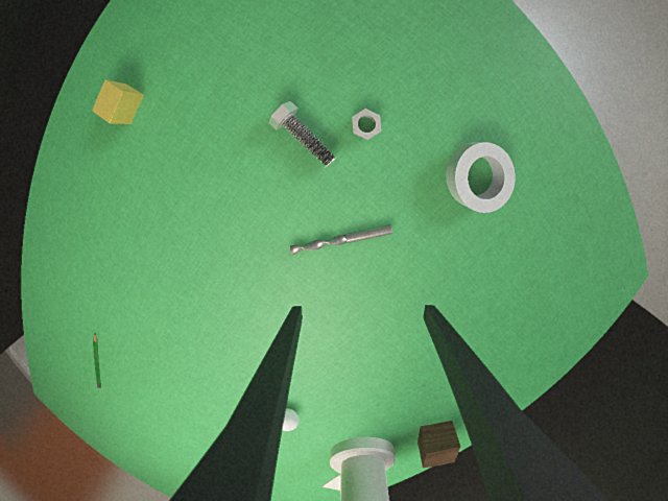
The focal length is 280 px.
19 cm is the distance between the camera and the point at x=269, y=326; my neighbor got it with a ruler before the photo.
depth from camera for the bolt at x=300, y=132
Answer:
around 13.7 cm
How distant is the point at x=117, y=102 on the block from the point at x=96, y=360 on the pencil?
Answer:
around 26.4 cm
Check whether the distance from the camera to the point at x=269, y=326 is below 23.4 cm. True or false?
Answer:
true
